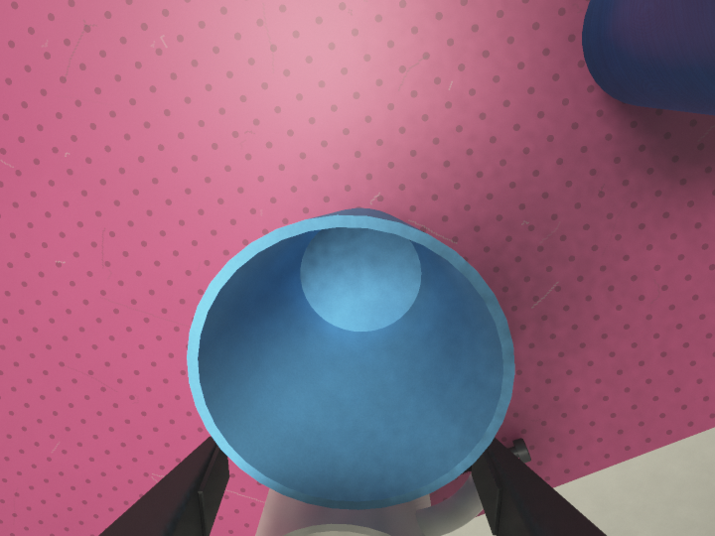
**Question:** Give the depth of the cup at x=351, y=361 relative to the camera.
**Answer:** 19.8 centimetres.

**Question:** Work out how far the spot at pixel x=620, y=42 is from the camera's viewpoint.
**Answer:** 15.1 centimetres.

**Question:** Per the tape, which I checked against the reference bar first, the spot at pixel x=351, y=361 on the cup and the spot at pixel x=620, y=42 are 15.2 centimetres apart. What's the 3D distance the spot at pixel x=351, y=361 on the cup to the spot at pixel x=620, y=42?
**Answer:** 15.2 centimetres.

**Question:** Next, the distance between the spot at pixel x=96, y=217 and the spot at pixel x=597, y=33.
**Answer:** 22.2 centimetres.

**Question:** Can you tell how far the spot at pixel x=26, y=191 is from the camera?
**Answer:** 21.1 centimetres.

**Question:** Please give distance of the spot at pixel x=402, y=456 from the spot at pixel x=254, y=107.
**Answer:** 15 centimetres.

